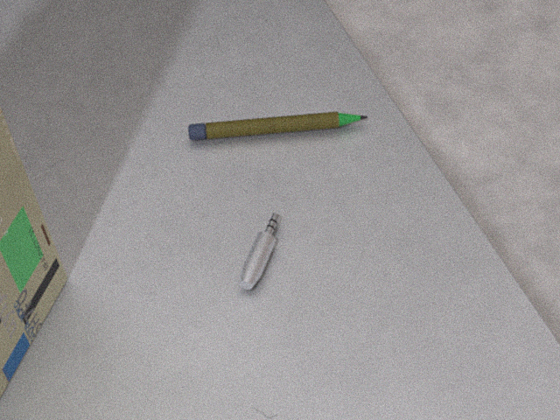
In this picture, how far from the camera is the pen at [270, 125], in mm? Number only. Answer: 413
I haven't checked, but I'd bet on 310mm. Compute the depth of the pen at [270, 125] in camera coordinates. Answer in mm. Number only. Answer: 413
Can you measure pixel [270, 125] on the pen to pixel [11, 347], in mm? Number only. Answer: 159
